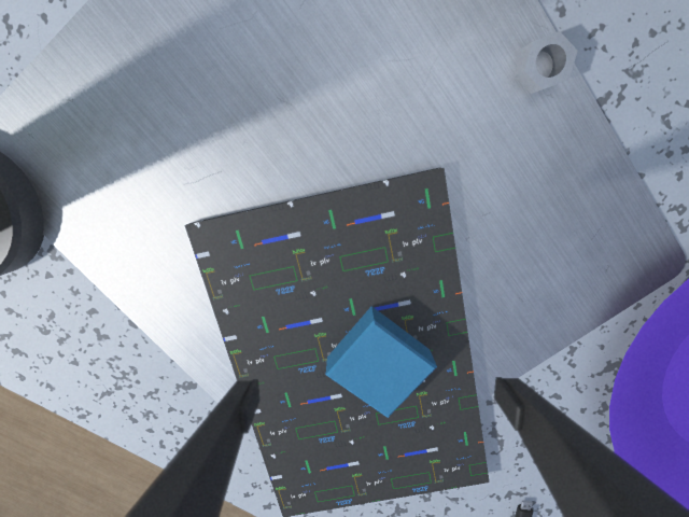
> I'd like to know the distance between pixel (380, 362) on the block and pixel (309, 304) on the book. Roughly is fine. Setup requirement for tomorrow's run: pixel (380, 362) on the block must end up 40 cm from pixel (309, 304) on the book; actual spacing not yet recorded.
6 cm
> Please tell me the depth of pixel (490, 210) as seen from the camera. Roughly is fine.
24 cm
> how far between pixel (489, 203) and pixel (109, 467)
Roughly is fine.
171 cm
